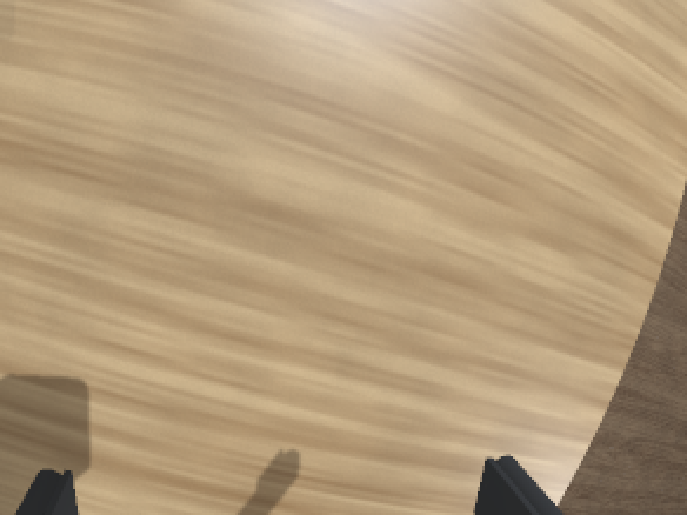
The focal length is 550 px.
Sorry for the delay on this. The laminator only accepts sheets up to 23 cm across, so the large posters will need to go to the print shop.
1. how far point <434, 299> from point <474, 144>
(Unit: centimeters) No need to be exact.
5
